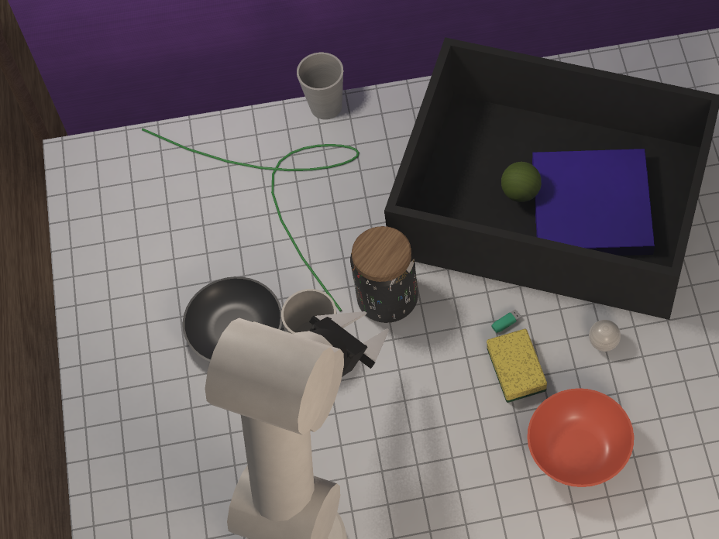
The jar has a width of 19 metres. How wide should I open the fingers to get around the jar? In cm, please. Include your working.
19 metres can't be right, so I'll go by the picture.
Depth ≈ 195.2 cm
Edge pixels: (353, 280), (415, 269)
Apparent size = √((415 − 353)² + (280 − 269)²) = 63 px
Focal length ≈ 1490 px
Actual size = depth × apparent size ÷ focal length = 195.2 × 63 ÷ 1490 = 8.3 cm
